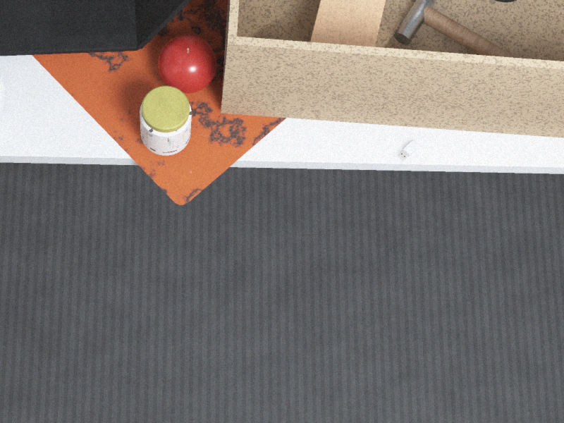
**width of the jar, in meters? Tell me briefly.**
It measures about 0.07 meters.

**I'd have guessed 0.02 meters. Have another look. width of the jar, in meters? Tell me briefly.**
The jar: about 0.07 meters.

